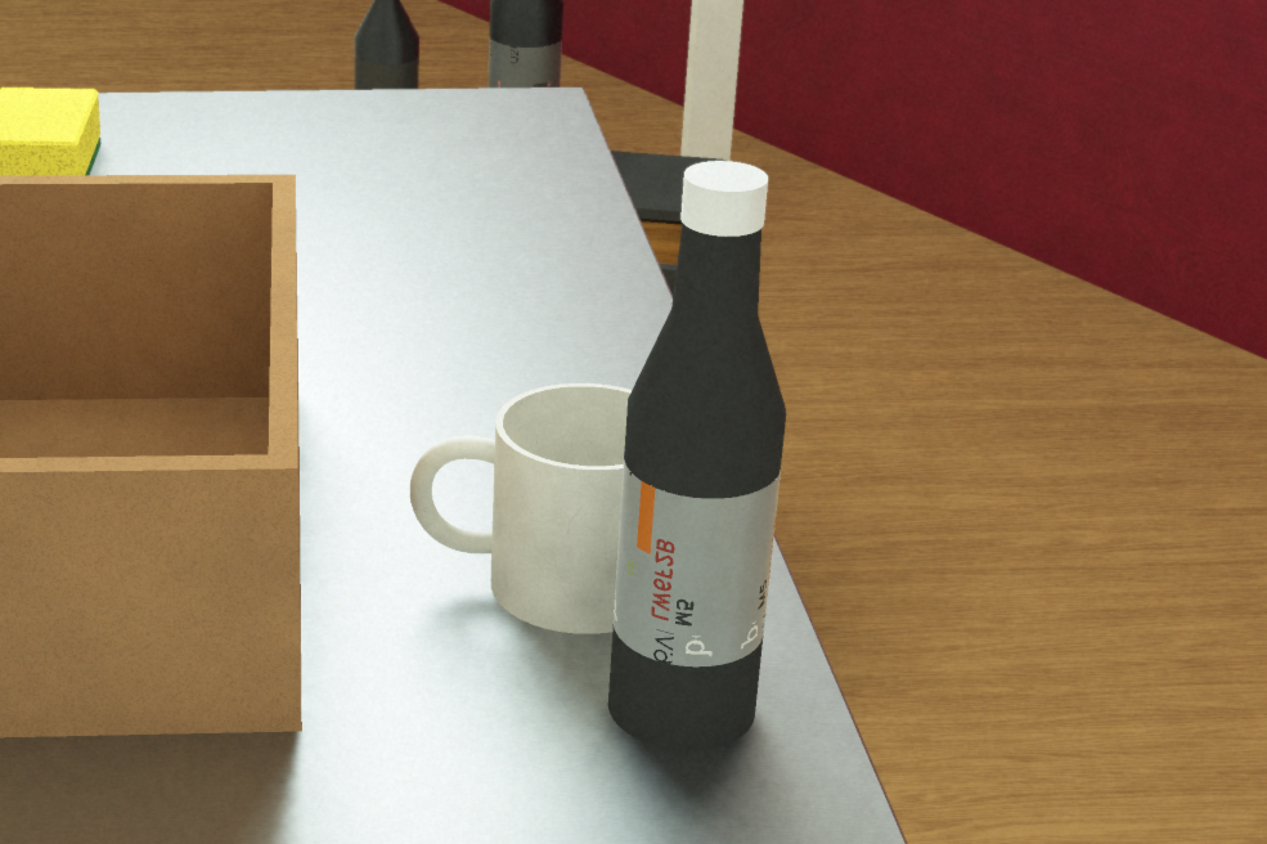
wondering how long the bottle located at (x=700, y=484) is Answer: Estimated 9.3 in.
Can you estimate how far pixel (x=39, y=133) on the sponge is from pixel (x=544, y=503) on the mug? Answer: That's roughly 22.5 in.
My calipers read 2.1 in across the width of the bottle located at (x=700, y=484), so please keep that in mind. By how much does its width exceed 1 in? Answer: Going by the figure you gave, it's 1.1 in.
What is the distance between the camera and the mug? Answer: That's 33.7 in.
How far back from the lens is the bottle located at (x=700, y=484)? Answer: 29.9 in from the camera.
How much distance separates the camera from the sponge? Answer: It's 49.6 in away.
